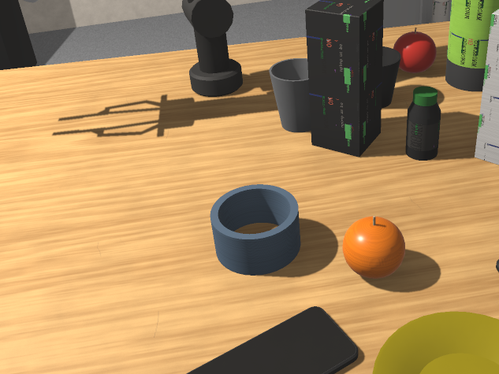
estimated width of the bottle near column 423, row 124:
1.6 in.
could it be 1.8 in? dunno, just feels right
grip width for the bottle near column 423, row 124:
1.6 in.
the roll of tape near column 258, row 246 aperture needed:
3.5 in.
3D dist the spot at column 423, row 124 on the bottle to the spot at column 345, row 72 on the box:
4.7 in.
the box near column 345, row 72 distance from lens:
28.5 in.
